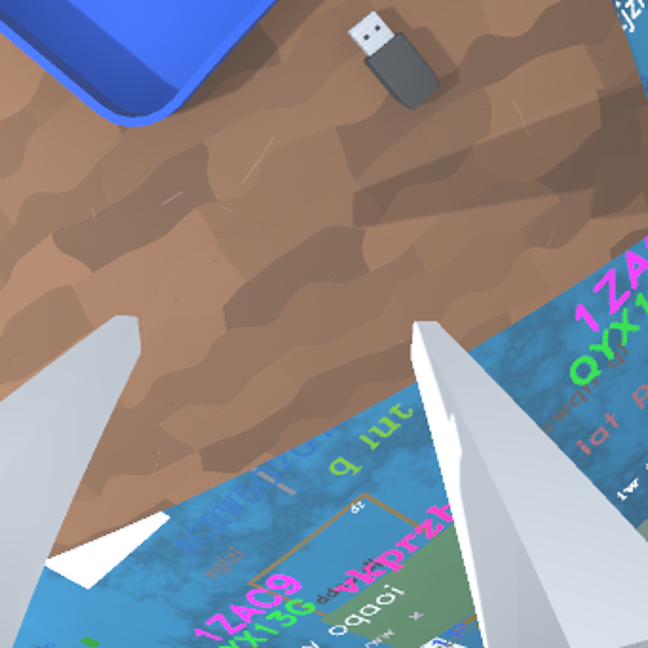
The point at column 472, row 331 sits 23.9 centimeters from the camera.
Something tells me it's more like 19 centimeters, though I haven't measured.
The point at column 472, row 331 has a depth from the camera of 23.9 centimeters.
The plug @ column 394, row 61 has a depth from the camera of 17.6 centimeters.
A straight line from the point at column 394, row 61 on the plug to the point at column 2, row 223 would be 16.3 centimeters long.
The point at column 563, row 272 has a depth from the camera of 23.4 centimeters.
